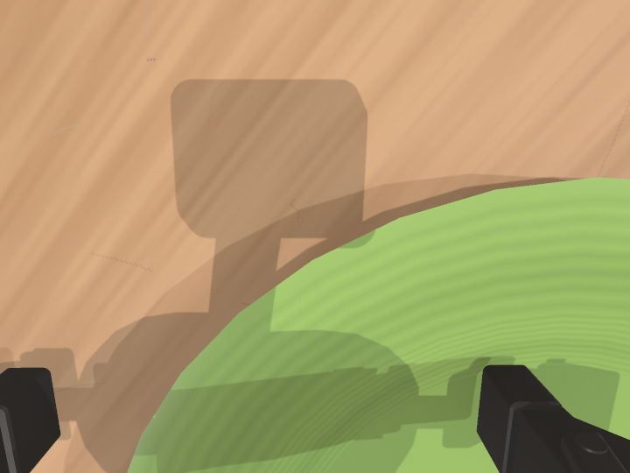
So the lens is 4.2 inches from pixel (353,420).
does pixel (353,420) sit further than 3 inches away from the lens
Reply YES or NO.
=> YES.
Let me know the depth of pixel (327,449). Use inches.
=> 4.3 inches from the camera.
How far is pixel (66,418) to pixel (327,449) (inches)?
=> I get 2.8 inches.
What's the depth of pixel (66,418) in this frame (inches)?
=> Depth: 4.5 inches.
